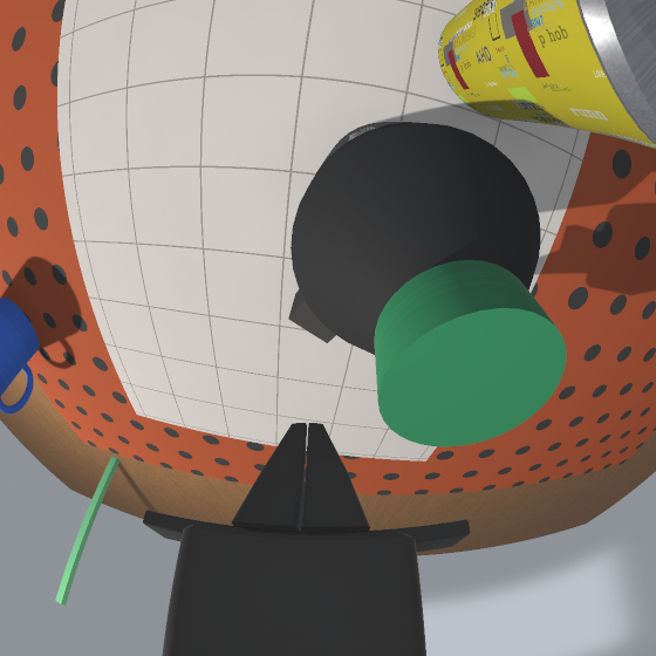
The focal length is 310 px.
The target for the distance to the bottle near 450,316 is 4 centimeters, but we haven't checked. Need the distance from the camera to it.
3.5 centimeters

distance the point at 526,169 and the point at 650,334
24.5 centimeters

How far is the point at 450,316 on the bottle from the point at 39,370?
49.8 centimeters

